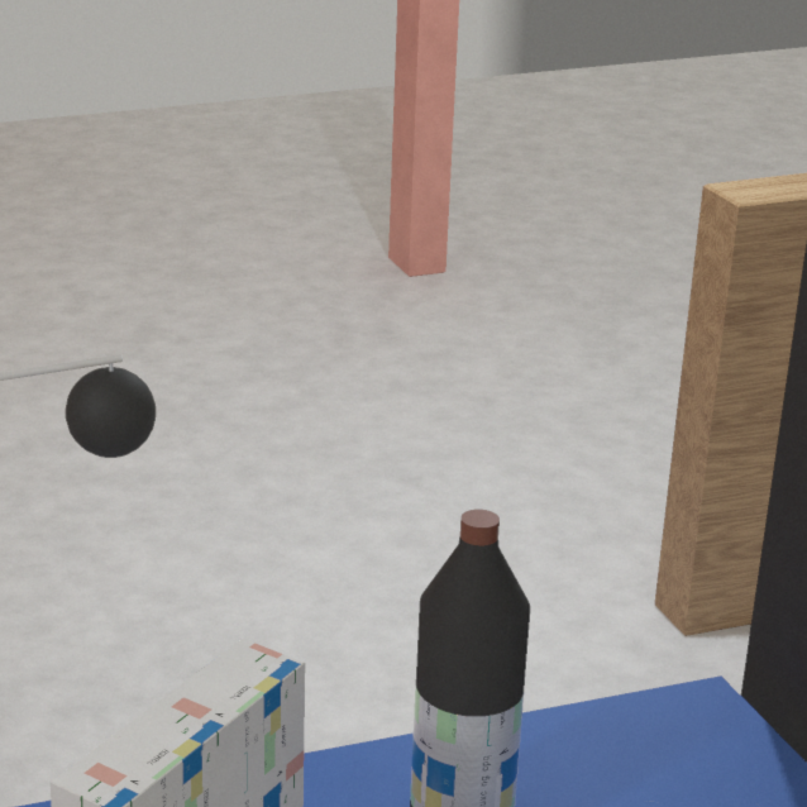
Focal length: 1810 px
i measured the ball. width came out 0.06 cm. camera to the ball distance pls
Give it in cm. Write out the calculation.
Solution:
0.06 cm can't be right, so I'll go by the picture.
Physical span ≈ 6.4 cm
Opposite edges: (66, 412), (154, 412)
Span in the image = 154 - 66 = 88 px
Depth = focal length × physical span / span in the image = 1810 × 6.4 / 88 = 131.6 cm
